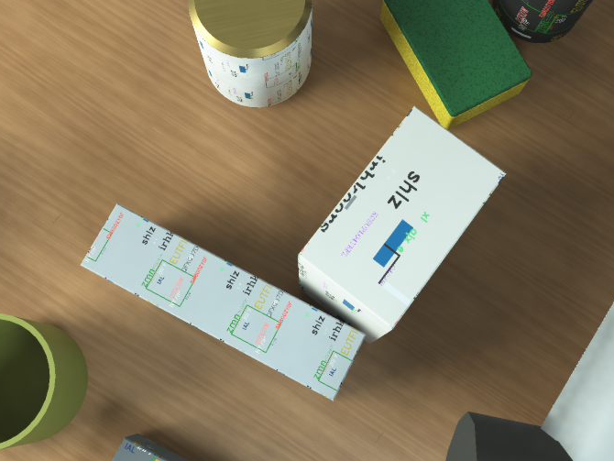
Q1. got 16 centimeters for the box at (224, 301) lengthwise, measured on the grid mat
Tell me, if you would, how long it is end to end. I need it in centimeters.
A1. 16 centimeters end to end.

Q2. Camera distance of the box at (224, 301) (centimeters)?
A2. 52 centimeters.

